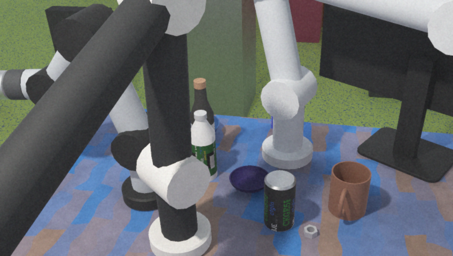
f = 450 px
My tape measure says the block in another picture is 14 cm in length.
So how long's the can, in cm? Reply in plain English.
around 13.3 cm
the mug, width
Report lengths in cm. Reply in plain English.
8 cm, roughly.
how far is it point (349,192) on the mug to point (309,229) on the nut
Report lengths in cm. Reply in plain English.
Roughly 11.6 cm.
